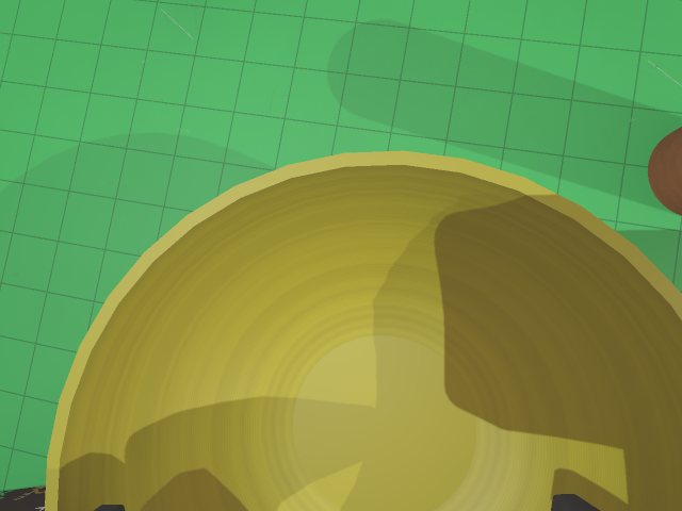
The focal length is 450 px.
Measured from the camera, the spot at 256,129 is 15.6cm away.
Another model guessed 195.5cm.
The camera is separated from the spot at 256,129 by 15.6cm.
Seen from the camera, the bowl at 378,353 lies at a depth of 14.1cm.
